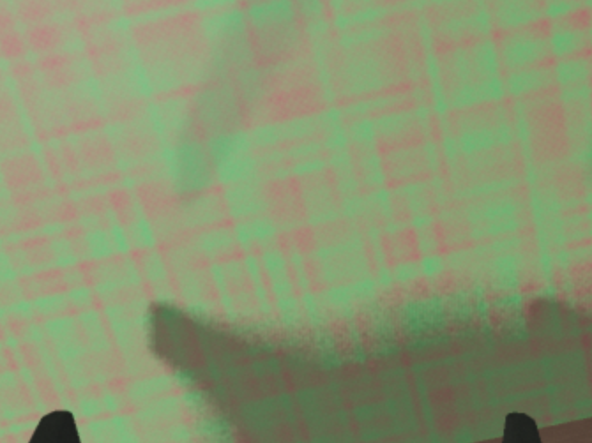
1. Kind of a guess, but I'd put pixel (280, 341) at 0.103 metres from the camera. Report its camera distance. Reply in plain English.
Looks like 0.135 metres.
